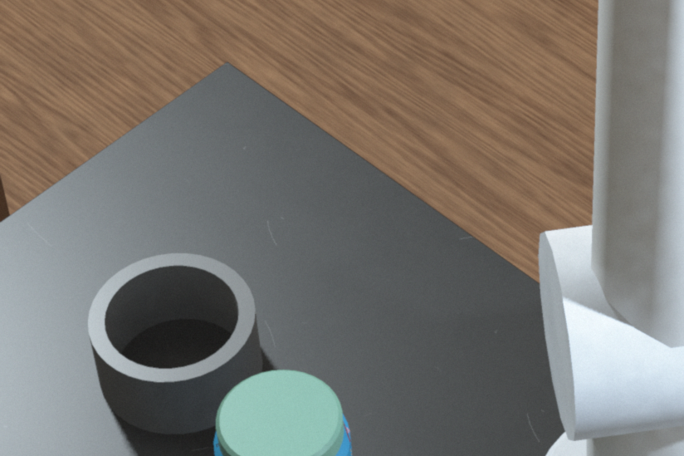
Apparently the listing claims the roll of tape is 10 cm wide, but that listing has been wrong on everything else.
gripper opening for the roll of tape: 9 cm.
